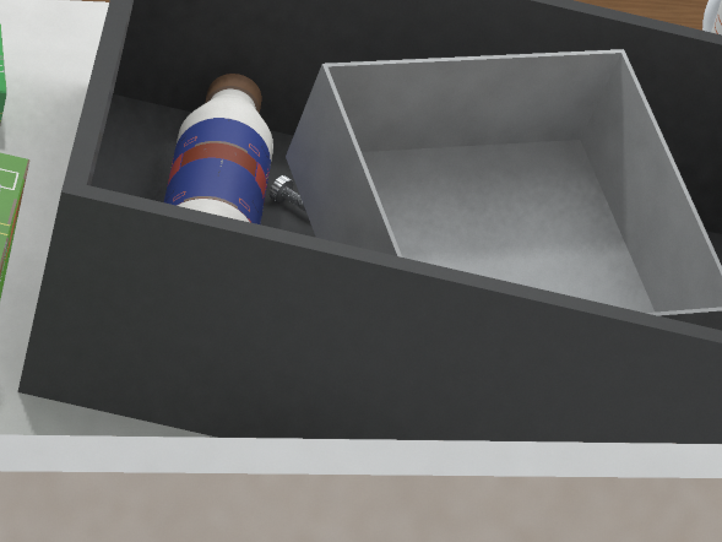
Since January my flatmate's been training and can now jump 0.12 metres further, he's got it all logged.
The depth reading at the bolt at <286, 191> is 2.1 metres.
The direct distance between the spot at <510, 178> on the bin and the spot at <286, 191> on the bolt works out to 0.12 metres.
